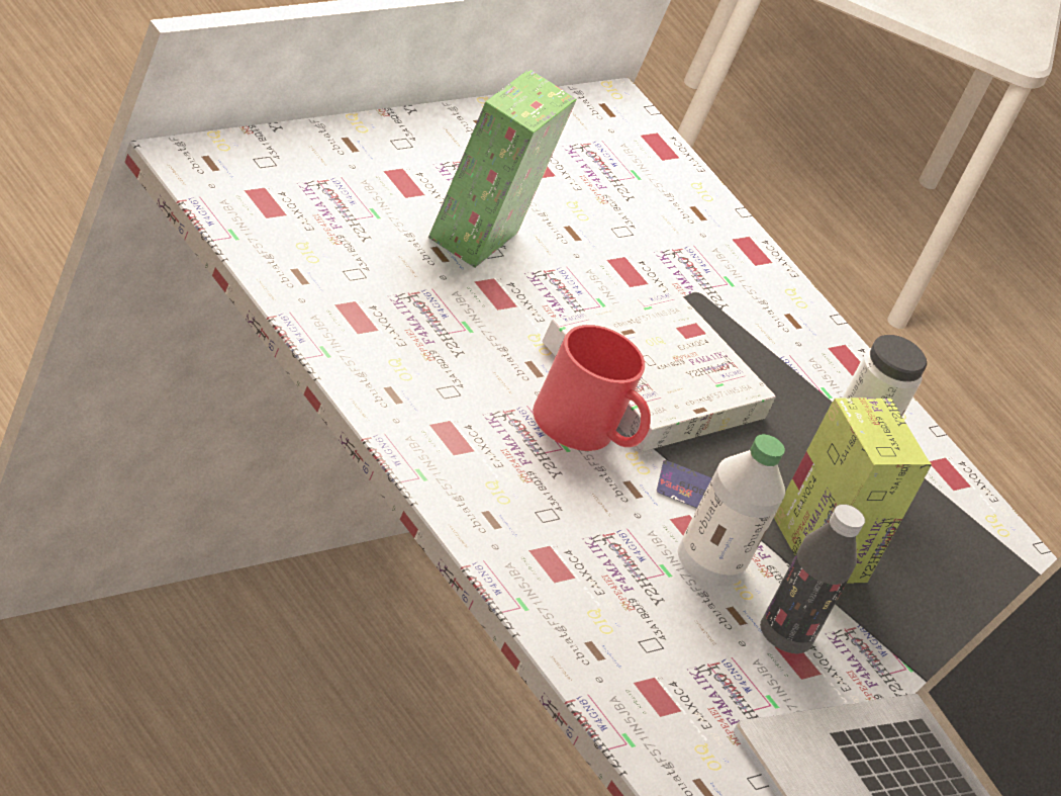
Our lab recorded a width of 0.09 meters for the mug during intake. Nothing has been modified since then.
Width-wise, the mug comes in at 0.09 meters.
